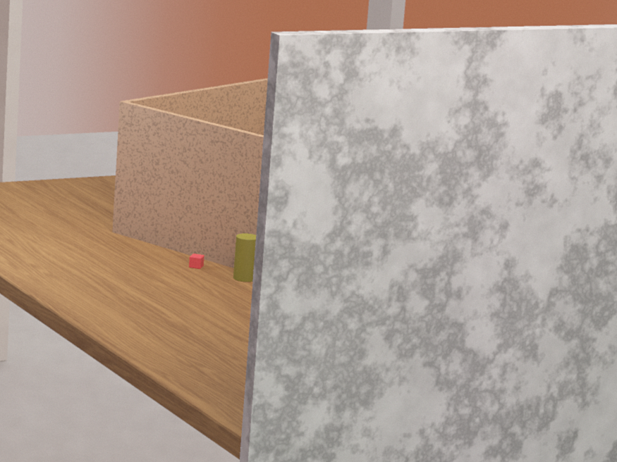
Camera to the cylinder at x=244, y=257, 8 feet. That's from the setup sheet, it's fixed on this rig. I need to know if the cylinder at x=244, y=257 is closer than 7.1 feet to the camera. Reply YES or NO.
NO

